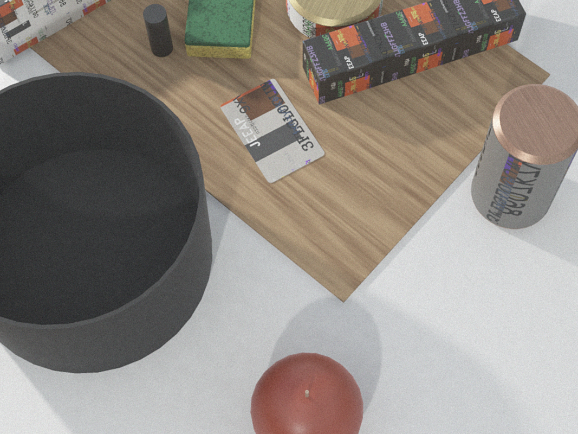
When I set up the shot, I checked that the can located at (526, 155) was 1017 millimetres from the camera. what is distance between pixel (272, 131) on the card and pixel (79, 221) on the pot I get 234 millimetres.
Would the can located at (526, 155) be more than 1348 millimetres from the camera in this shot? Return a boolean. False
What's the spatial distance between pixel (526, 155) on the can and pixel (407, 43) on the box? It comes to 238 millimetres.
